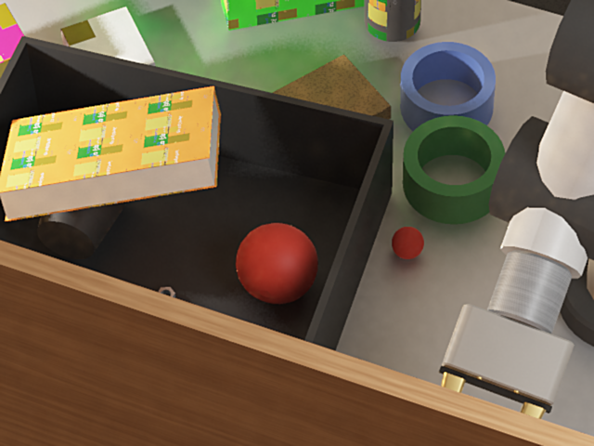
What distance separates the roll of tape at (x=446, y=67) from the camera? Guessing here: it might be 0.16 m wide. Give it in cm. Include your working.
Actual size ≈ 9.9 cm
Endpoints: (401, 88), (495, 81)
Size in the image = √((495 - 401)² + (88 - 81)²) = 94 px
Focal length ≈ 2200 px
Depth = focal length × actual size / size in the image = 2200 × 9.9 / 94 = 231.7 cm
